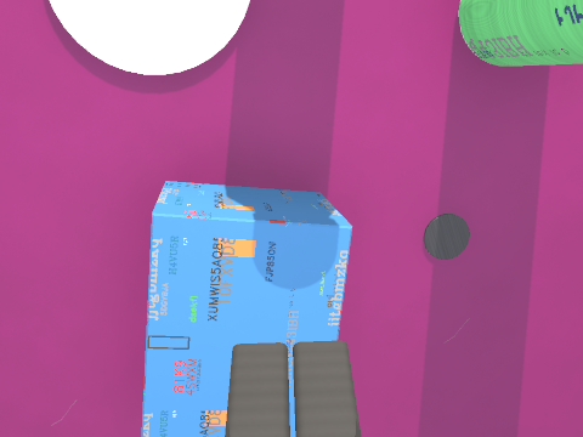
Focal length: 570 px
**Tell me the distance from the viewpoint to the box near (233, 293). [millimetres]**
228 millimeters

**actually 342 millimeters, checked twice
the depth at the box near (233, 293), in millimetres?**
342 millimeters

